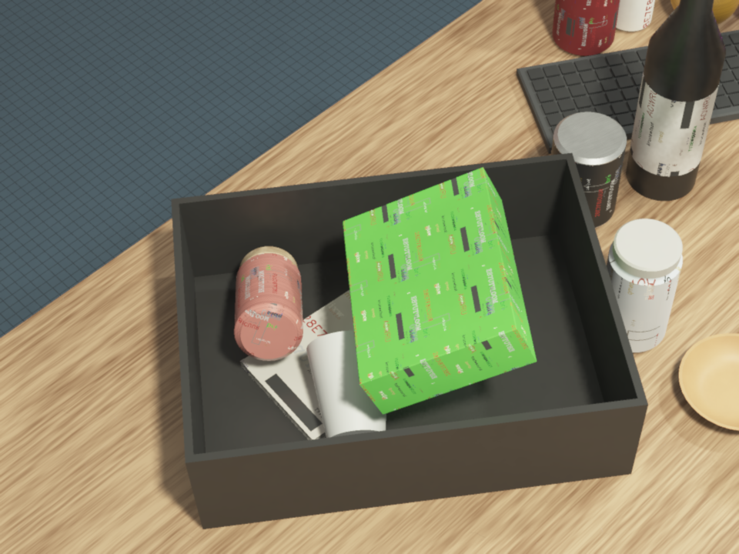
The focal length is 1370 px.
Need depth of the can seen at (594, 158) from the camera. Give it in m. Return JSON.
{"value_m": 1.38}
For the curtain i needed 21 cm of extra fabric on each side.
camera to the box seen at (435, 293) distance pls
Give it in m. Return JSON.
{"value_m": 1.22}
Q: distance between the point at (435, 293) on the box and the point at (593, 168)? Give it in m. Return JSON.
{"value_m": 0.27}
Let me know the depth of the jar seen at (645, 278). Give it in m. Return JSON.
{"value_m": 1.27}
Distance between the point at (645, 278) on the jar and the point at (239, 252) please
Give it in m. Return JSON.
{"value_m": 0.42}
